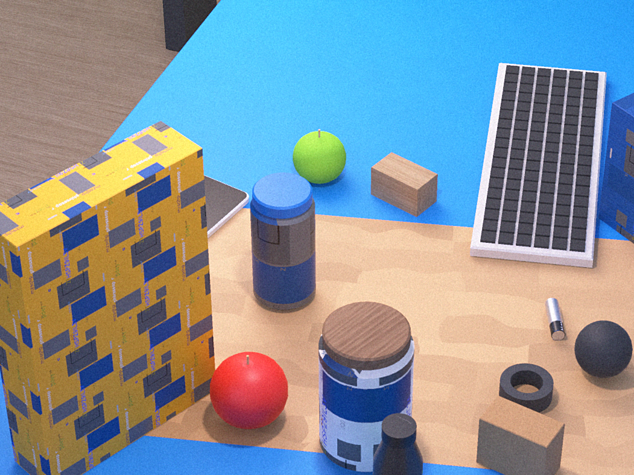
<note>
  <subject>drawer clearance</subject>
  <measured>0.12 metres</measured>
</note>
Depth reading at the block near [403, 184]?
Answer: about 1.97 metres
